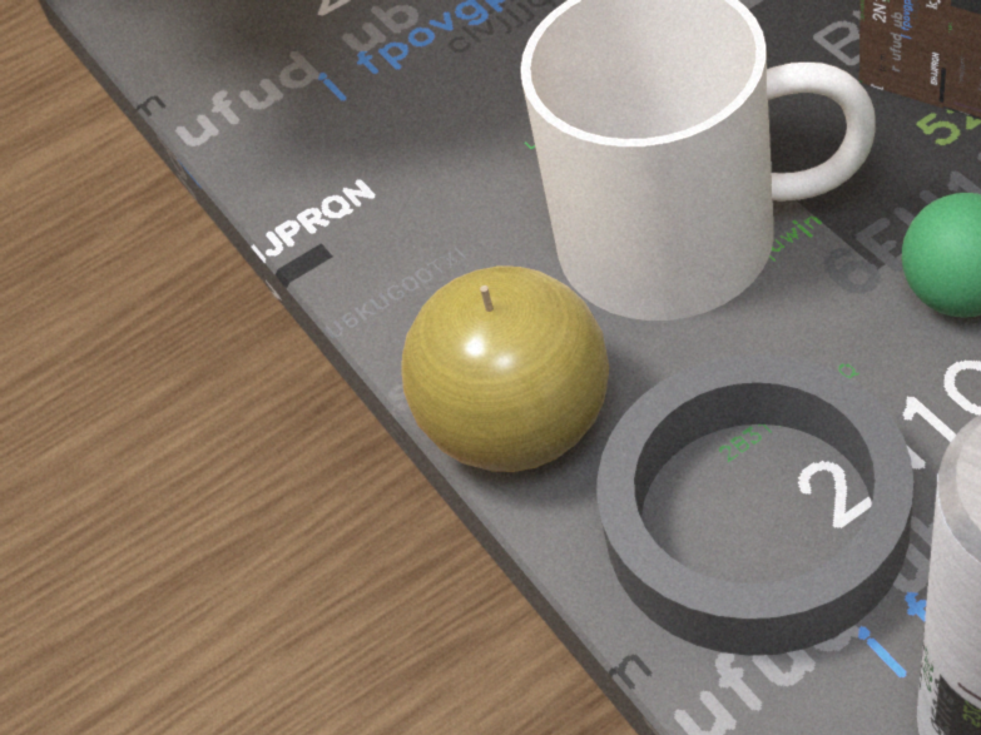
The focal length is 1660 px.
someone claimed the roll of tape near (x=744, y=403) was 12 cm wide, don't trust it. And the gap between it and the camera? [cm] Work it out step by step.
True span ≈ 9.7 cm
Endpoints: (599, 505), (911, 505)
Apparent span = 911 - 599 = 312 px
Distance from the camera = focal length · true span / apparent span = 1660 · 9.7 / 312 = 51.6 cm
